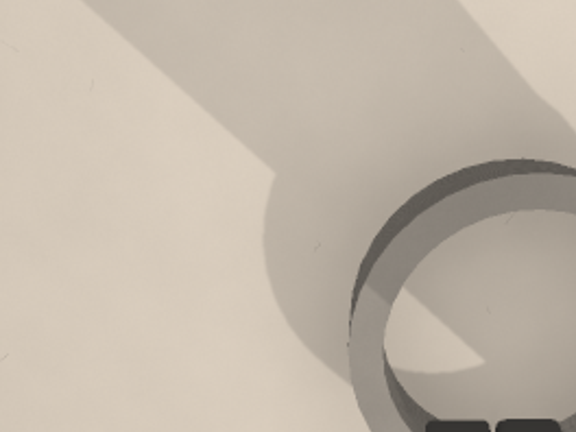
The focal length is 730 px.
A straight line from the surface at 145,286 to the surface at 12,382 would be 0.05 metres long.
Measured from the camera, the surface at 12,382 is 0.224 metres away.
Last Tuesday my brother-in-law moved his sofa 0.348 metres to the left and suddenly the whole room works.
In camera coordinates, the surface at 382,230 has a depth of 0.199 metres.
